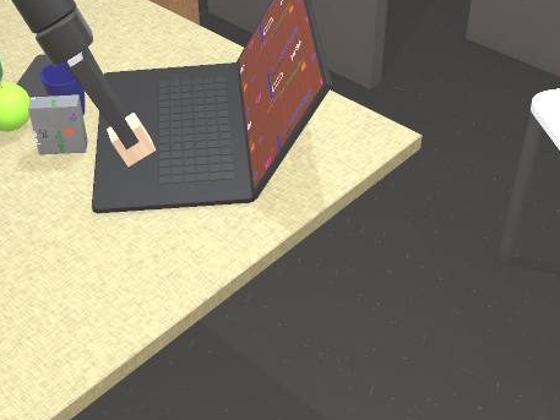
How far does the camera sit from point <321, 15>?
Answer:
2.63 m.
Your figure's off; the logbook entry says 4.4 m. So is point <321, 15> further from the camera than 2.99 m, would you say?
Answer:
Yes.
